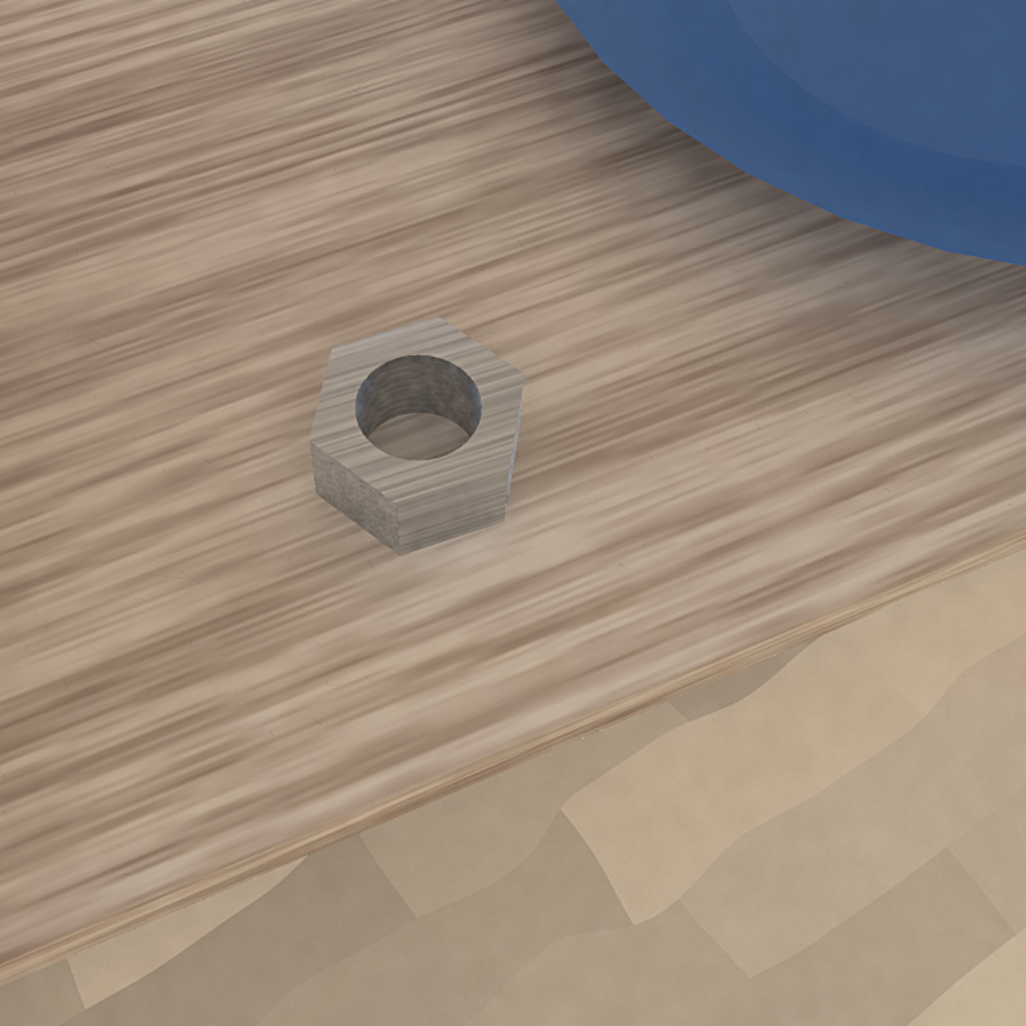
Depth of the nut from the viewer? The nut sits about 24 centimetres away.
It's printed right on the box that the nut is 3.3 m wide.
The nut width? I think there's been a mix-up: it looks like 3.3 centimetres, not 3.3 m.
